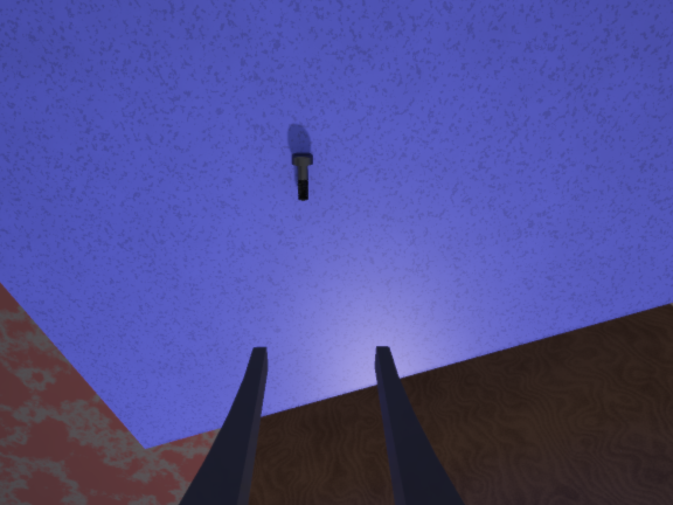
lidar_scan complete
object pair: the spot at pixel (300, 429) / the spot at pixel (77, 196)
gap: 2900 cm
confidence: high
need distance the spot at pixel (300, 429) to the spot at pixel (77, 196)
It looks closer to 58.7 cm, so I'd double-check that 2900 cm.
